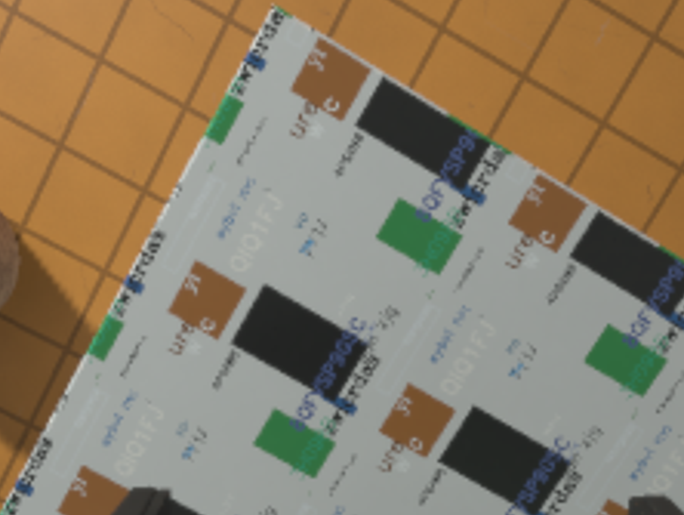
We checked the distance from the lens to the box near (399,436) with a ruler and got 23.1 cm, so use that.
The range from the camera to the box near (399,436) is 23.1 cm.
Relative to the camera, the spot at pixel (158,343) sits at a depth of 22.9 cm.
